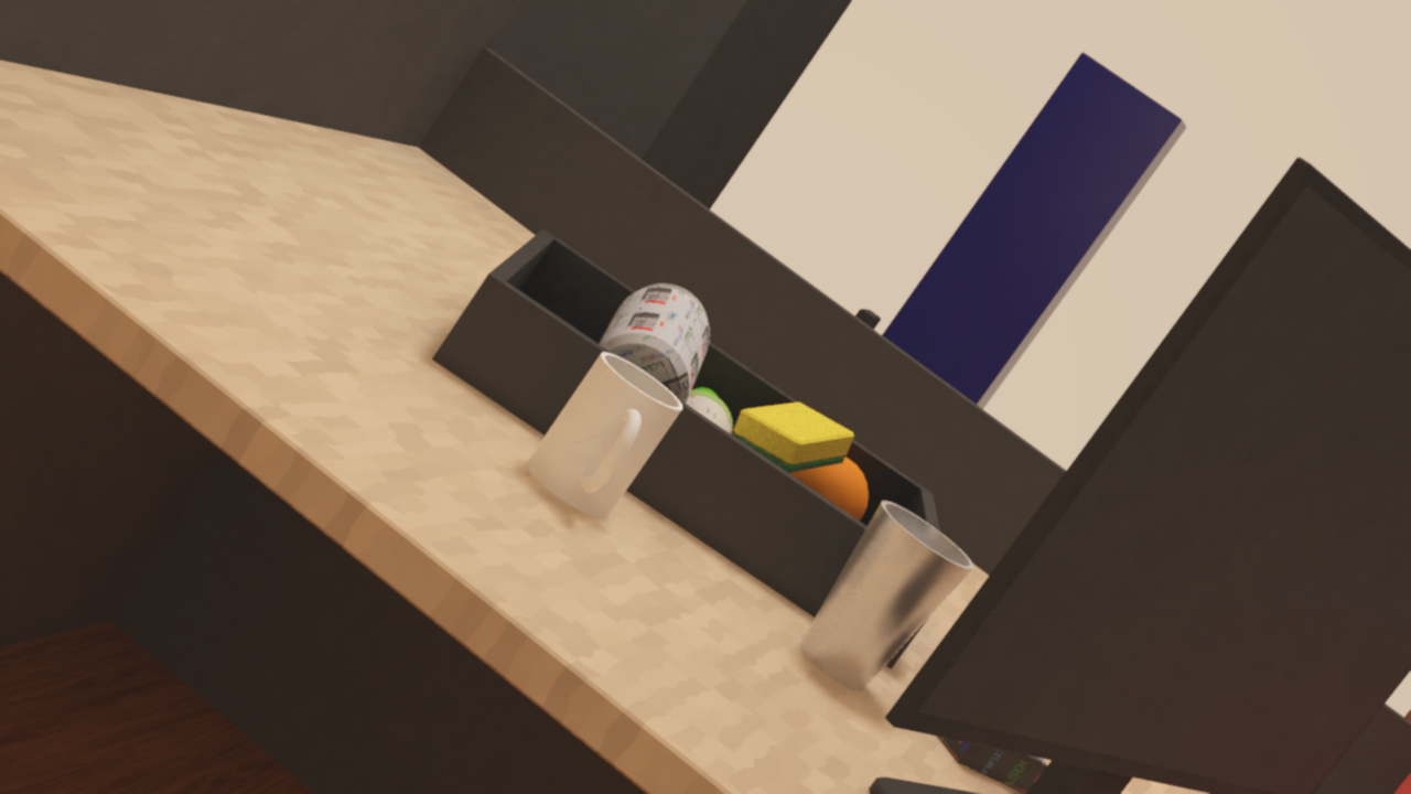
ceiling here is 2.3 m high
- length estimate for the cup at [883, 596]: 0.13 m
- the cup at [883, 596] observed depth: 1.45 m
